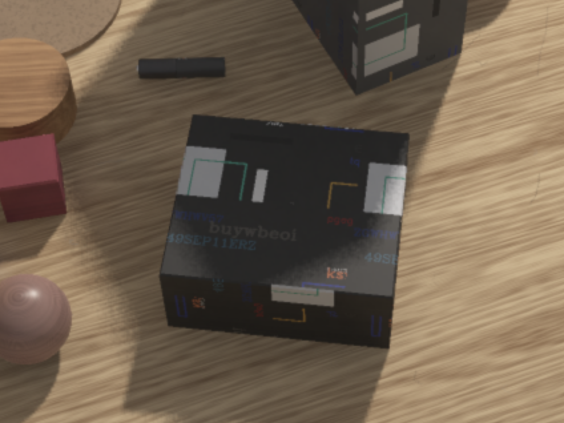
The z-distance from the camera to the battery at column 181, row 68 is 73.1 cm.
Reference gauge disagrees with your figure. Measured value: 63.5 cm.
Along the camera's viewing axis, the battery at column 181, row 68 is 63.5 cm out.
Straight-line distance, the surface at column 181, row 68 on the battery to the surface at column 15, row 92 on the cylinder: 7.3 cm.
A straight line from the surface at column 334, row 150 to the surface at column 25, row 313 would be 13.4 cm long.
